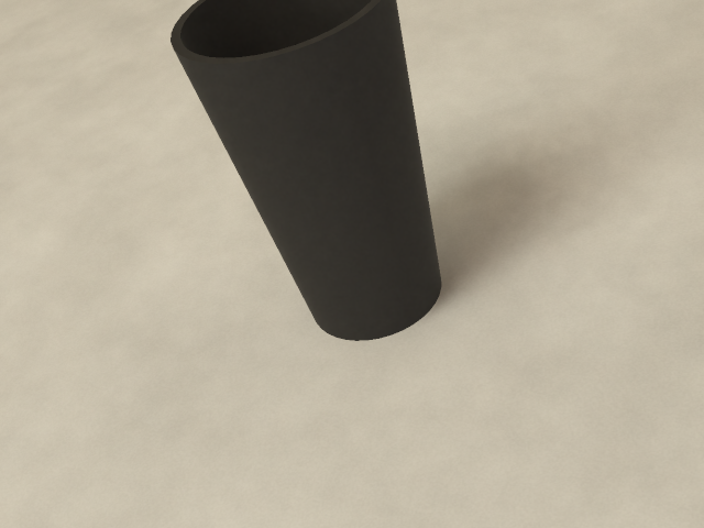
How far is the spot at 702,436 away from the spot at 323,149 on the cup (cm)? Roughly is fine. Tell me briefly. About 13 cm, straight-line.
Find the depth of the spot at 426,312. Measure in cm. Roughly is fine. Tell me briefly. 35 cm from the camera.
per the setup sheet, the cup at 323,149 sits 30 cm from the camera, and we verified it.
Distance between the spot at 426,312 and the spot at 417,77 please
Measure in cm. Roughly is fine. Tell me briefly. I get 17 cm.
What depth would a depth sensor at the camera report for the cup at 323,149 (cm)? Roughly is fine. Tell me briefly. You said it's 30 cm.
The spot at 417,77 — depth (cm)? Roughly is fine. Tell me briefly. It's 49 cm away.
